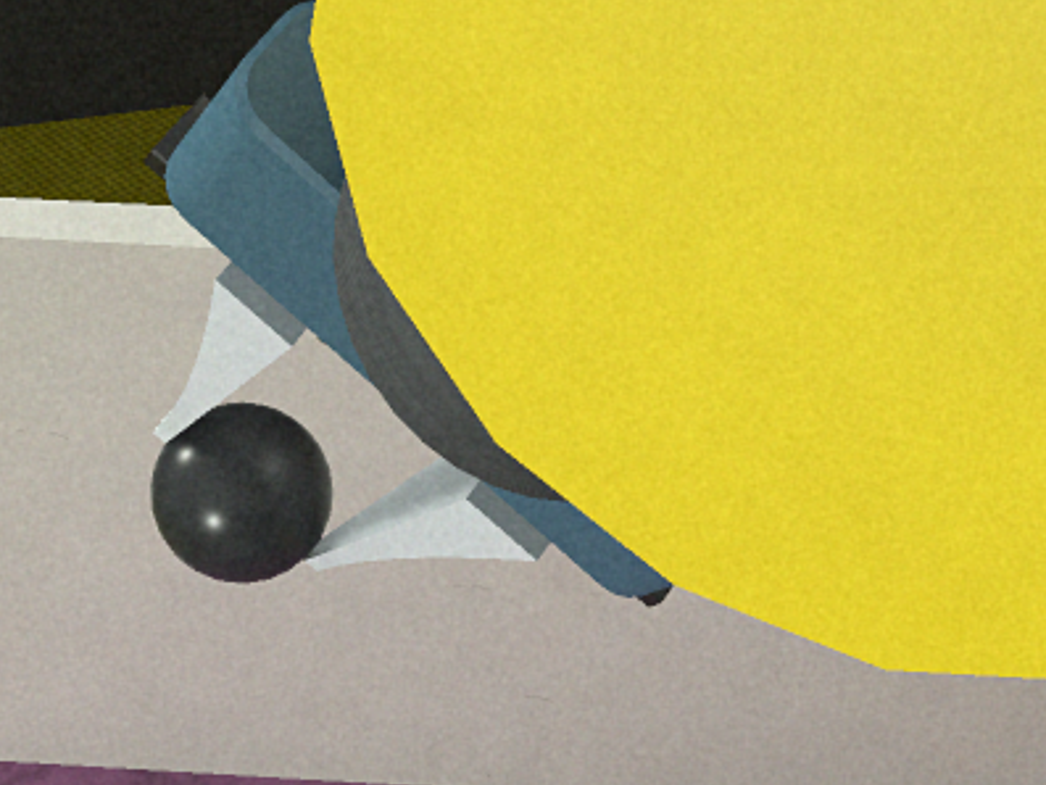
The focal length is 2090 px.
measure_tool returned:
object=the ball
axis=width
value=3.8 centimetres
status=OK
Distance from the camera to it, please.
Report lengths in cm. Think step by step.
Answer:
True size ≈ 3.8 cm (as stated)
Edges: (173, 547), (314, 441)
Size in pixels = sqrt((314 - 173)^2 + (547 - 441)^2) = 176 px
Distance from the camera = focal length * true size / size in pixels = 2090 * 3.8 / 176 = 45.1 cm
